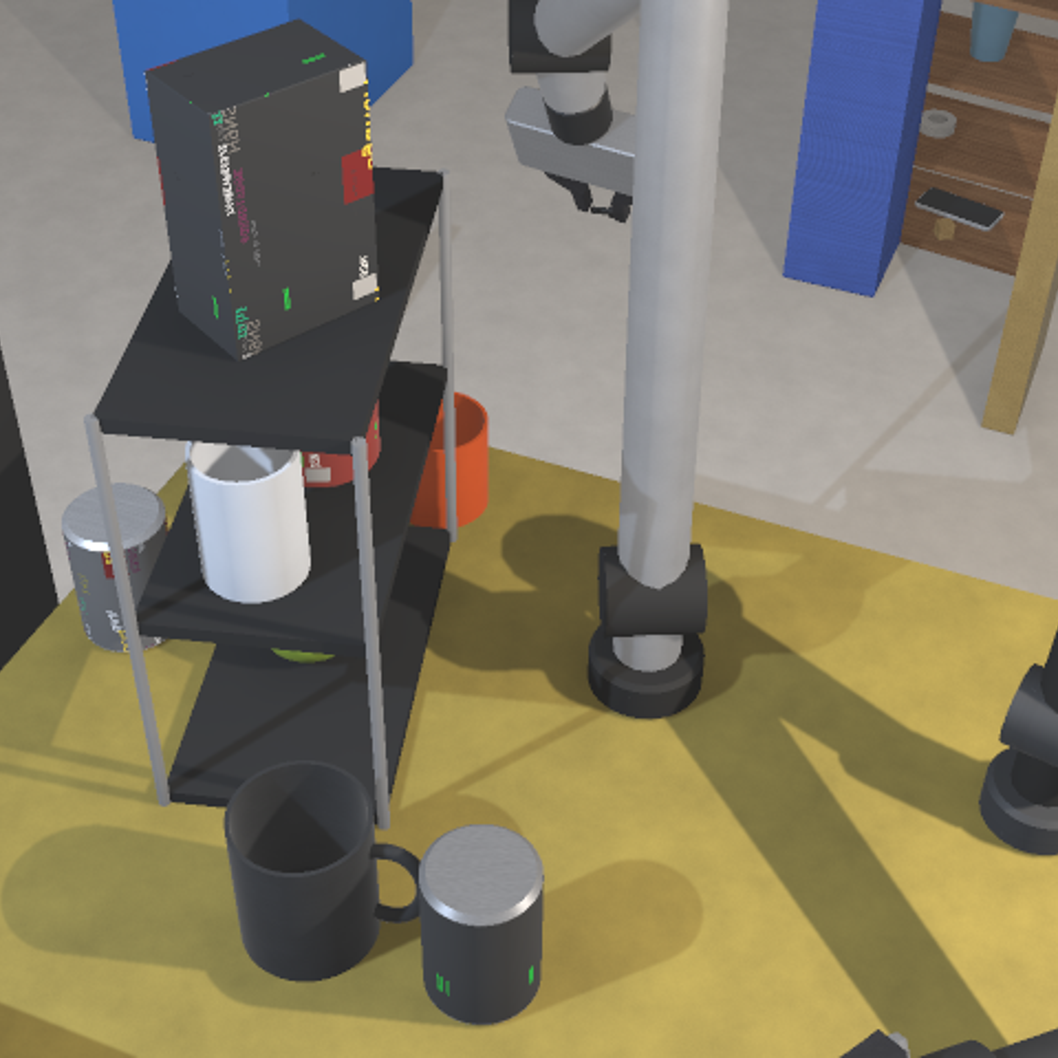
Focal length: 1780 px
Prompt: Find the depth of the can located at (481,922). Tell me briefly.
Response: Around 1021 millimeters.

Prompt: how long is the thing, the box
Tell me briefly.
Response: around 172 millimeters

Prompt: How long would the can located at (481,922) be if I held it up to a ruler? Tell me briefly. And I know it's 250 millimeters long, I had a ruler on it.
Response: It's 250 millimeters long.

